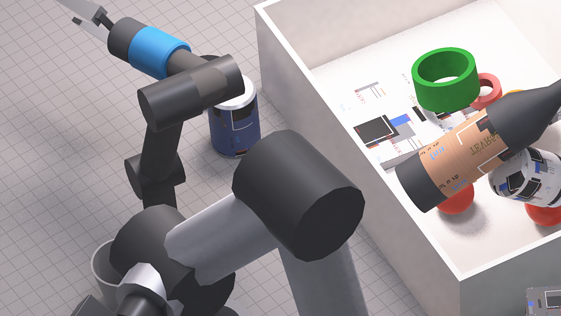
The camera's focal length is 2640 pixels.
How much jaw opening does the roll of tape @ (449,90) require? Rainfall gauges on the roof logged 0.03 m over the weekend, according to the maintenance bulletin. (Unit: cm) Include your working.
Depth ≈ 383.4 cm
Endpoints: (414, 86), (477, 73)
Span in the image = √((477 - 414)² + (86 - 73)²) = 64 px
Actual span = depth · span in the image / focal length = 383.4 · 64 / 2640 = 9.3 cm
